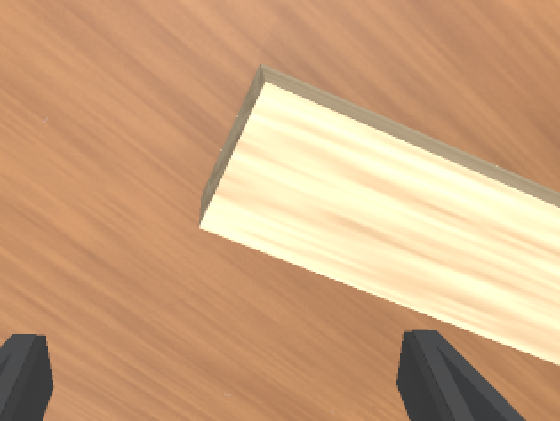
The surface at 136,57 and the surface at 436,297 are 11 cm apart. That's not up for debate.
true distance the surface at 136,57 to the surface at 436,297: 11 cm
